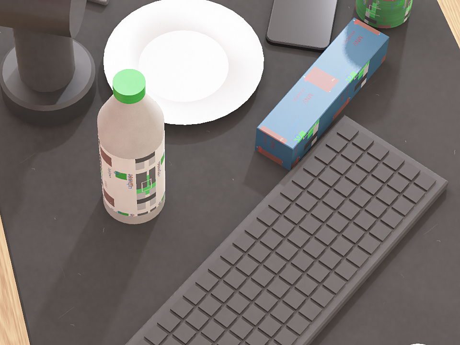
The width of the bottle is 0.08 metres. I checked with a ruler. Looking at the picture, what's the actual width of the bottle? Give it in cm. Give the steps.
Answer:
Physical span = 8.0 cm (from the question)
There's nothing to calculate: the width is 8.0 cm.
